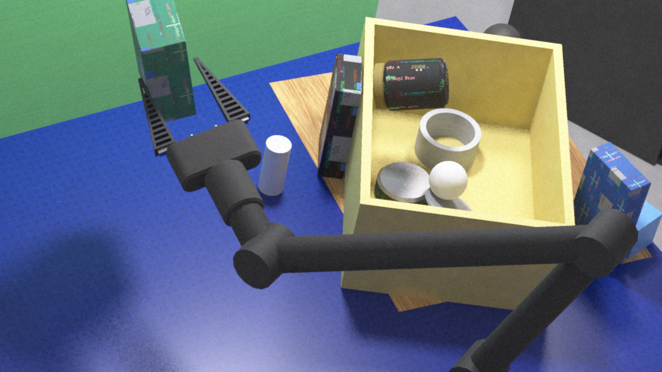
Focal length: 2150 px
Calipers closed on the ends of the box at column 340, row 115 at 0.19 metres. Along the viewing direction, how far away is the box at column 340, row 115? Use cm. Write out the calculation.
True size ~ 19.0 cm (given)
Edge pixels: (327, 176), (352, 55)
Size in the image = sqrt((352 - 327)**2 + (176 - 55)**2) = 124 px
Distance from the camera = focal length * true size / size in the image = 2150 * 19.0 / 124 = 329.4 cm
